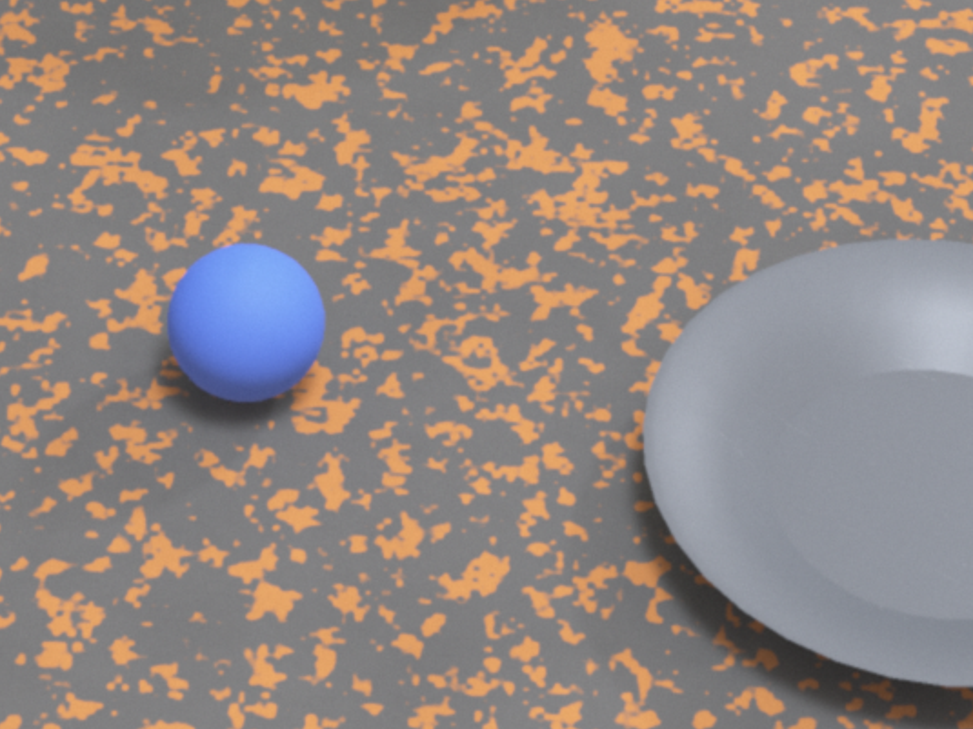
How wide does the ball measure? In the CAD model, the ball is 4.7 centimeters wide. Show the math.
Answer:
Physical size ≈ 4.7 cm, as given
There's nothing to calculate: the width is 4.7 cm.
